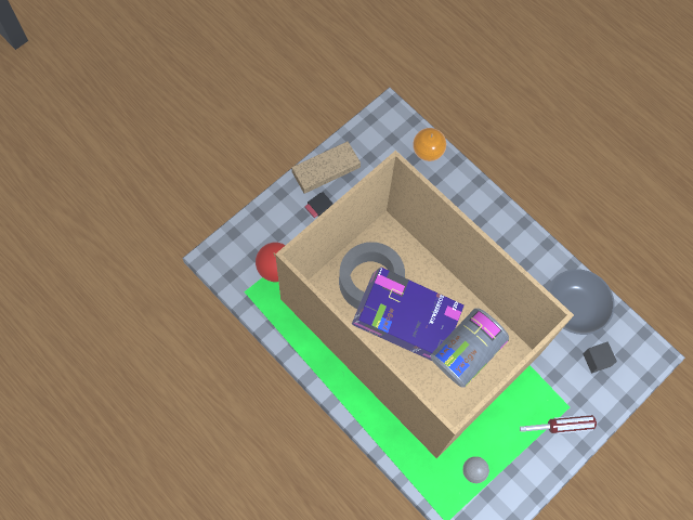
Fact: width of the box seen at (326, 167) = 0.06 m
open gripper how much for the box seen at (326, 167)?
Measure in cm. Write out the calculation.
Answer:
Physical span = 6.0 cm, as given
Answer: 6.0 cm
